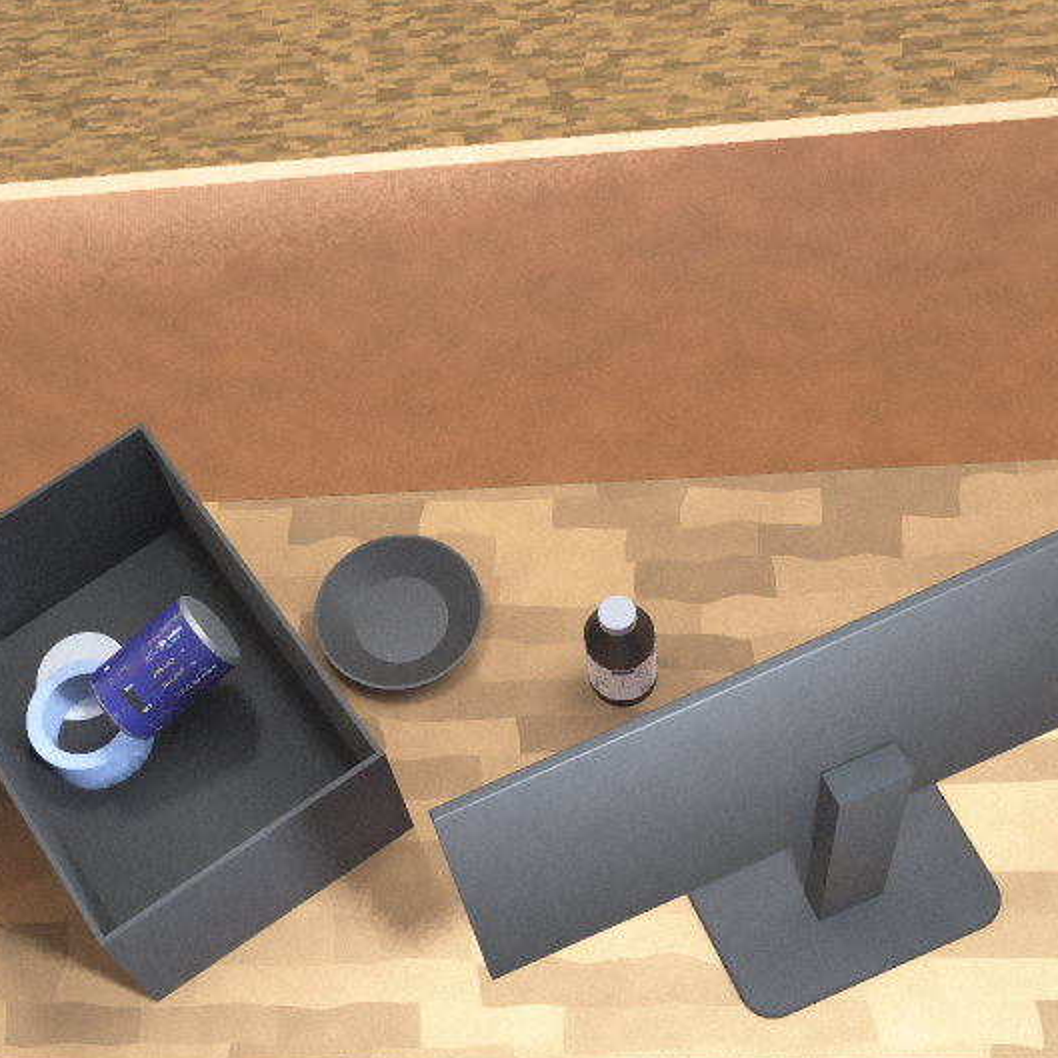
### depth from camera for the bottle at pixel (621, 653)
The depth of the bottle at pixel (621, 653) is 1.58 m.

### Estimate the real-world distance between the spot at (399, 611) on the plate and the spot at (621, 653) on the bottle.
The 3D distance between the spot at (399, 611) on the plate and the spot at (621, 653) on the bottle comes to 0.24 m.

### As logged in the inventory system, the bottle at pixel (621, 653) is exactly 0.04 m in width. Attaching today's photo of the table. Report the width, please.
The bottle at pixel (621, 653) has a width of 0.04 m.

